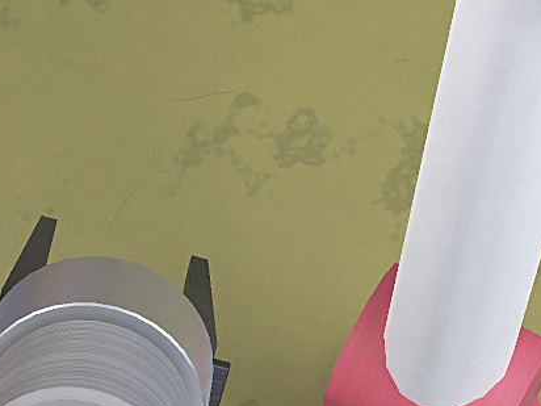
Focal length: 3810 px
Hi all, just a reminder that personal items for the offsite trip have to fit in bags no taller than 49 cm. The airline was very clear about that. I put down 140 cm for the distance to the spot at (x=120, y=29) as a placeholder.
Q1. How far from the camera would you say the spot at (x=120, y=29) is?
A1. 161 cm

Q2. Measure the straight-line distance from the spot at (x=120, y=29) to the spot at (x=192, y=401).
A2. 34 cm

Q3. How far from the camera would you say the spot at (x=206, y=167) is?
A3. 159 cm

